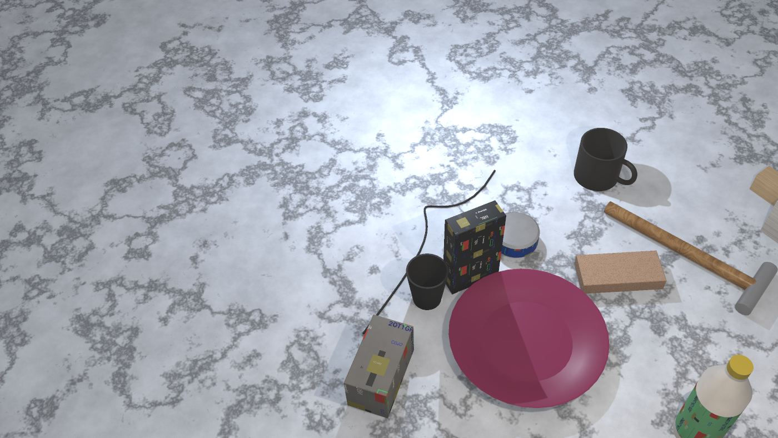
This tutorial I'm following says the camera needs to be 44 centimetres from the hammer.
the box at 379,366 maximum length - 15 centimetres
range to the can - 138 centimetres
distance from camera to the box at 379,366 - 118 centimetres
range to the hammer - 135 centimetres
